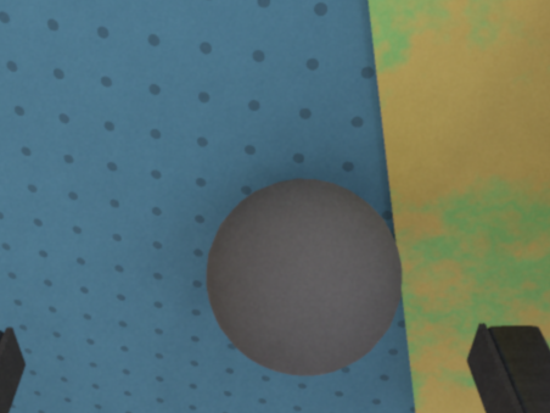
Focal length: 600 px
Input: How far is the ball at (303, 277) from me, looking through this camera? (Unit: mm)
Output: 112 millimetres
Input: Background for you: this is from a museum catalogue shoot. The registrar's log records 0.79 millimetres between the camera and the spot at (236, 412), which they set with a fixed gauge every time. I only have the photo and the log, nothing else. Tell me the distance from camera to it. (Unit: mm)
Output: About 204 millimetres, going by the photo. Is 0.79 millimetres a typo?
